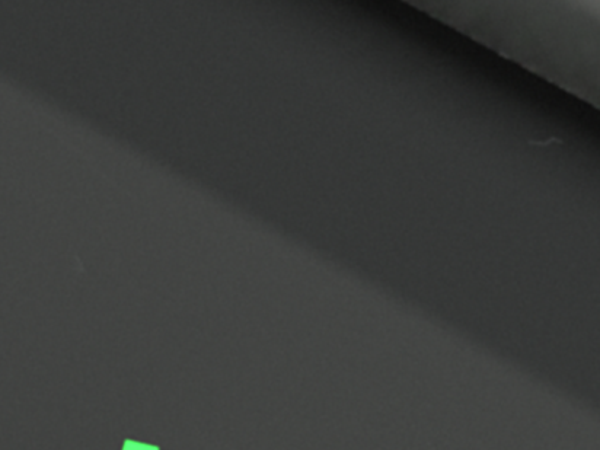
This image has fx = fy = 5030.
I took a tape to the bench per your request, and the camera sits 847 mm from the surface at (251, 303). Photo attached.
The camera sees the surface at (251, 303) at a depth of 847 mm.
